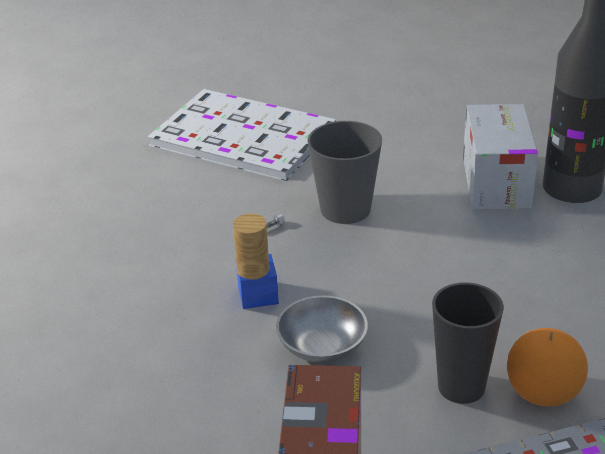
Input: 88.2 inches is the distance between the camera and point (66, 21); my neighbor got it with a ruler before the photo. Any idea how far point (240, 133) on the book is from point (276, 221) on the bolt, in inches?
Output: ~10.1 inches
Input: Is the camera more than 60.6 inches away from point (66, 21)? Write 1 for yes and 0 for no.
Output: 1
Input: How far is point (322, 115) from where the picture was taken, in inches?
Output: ~74.3 inches
